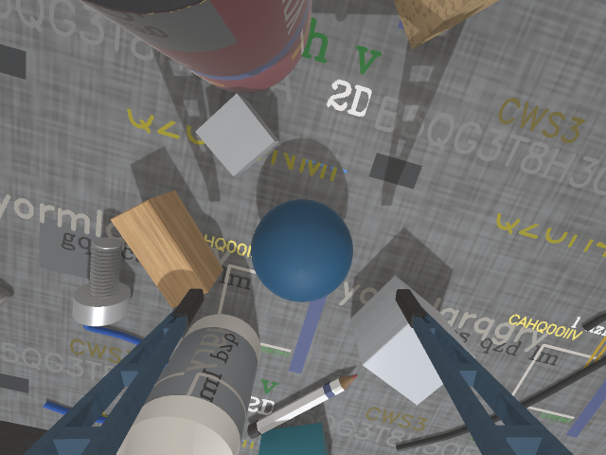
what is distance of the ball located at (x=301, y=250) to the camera The z-distance from the camera to the ball located at (x=301, y=250) is 130 mm.
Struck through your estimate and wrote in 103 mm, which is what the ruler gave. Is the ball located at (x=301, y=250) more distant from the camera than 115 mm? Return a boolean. False
